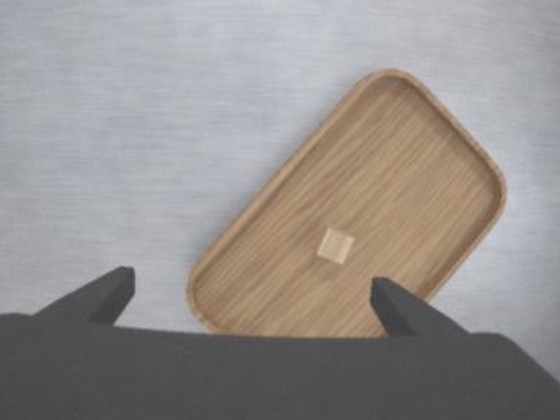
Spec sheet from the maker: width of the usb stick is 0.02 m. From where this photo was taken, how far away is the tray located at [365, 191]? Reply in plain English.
Depth: 0.389 m.
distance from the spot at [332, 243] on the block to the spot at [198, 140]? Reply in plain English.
0.14 m or so.
